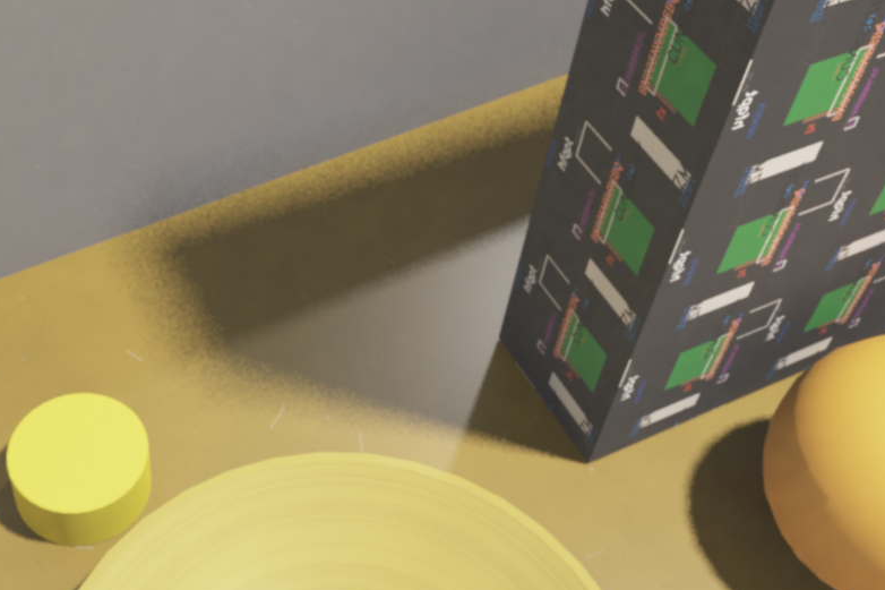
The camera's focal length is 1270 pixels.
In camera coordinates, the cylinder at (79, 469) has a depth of 376 mm.
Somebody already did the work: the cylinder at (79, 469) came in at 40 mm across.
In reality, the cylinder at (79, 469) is 40 mm wide.
